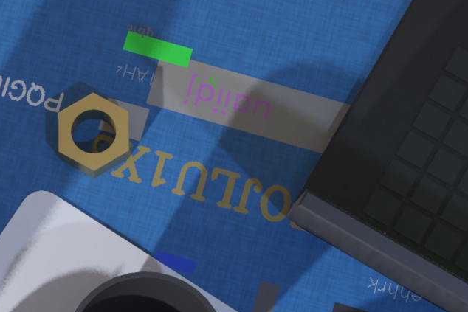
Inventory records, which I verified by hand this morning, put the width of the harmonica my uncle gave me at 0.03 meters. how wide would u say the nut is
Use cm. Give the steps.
Depth ≈ 79.8 cm
Endpoints: (58, 136), (128, 134)
Size in pixels = √((128 - 58)² + (136 - 134)²) = 70 px
Focal length ≈ 1450 px
Real size = depth · size in pixels / focal length = 79.8 · 70 / 1450 = 3.9 cm
